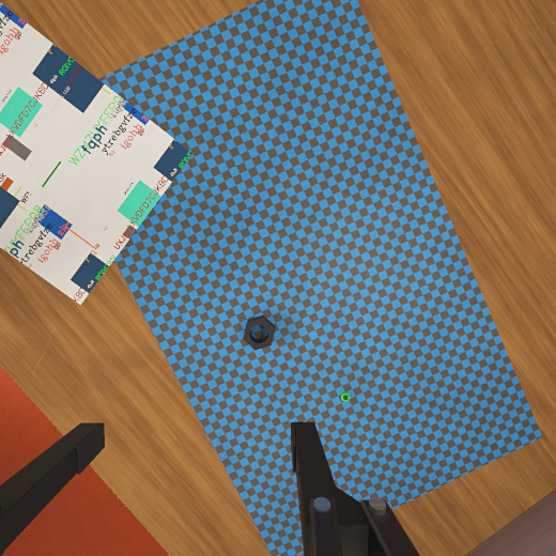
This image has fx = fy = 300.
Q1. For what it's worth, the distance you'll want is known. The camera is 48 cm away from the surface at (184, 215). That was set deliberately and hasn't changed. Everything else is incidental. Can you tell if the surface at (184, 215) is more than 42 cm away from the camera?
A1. Yes

